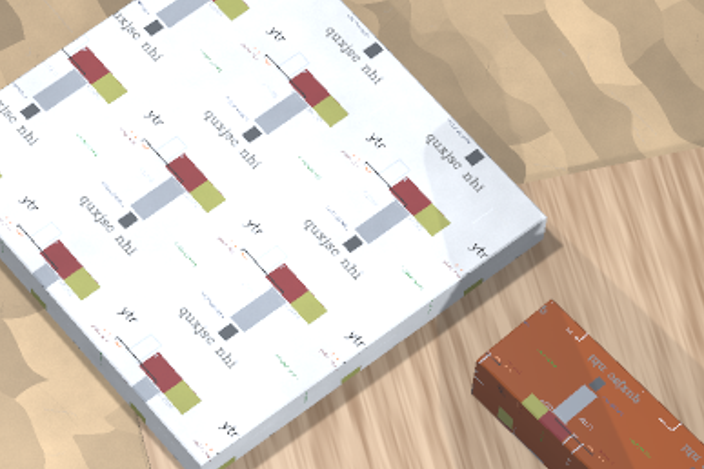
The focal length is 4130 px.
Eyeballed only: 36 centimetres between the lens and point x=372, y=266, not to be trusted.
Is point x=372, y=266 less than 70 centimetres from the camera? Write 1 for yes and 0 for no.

0

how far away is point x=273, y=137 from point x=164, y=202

They're about 6 centimetres apart.

